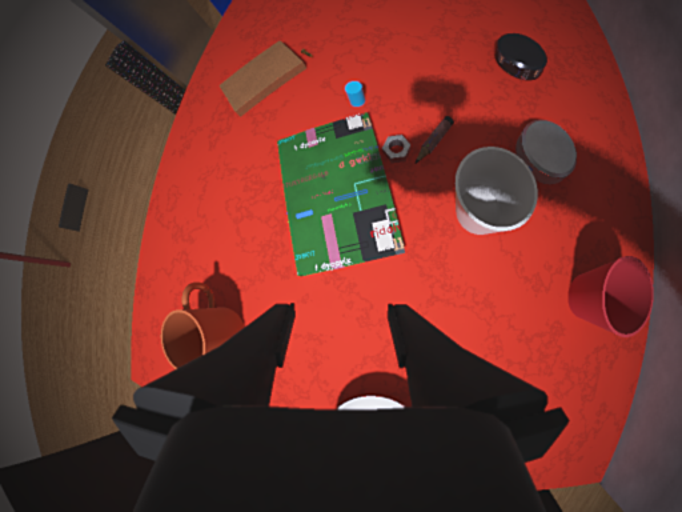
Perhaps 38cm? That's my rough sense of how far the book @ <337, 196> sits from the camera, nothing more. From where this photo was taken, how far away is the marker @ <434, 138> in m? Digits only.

0.346

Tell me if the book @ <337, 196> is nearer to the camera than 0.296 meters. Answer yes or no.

no

